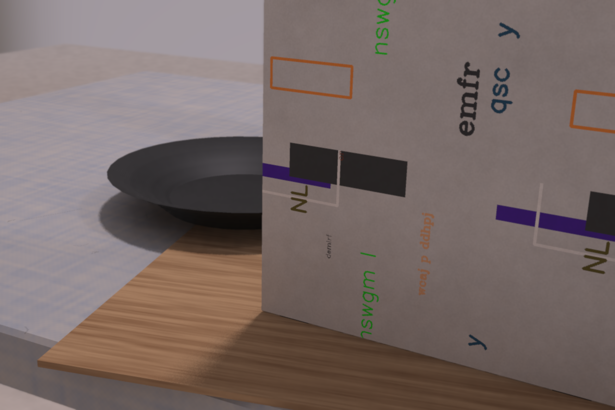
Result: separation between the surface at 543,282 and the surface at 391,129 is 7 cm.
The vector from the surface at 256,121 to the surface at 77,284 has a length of 32 cm.
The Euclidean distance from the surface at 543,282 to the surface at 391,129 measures 7 cm.
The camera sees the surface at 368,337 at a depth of 30 cm.
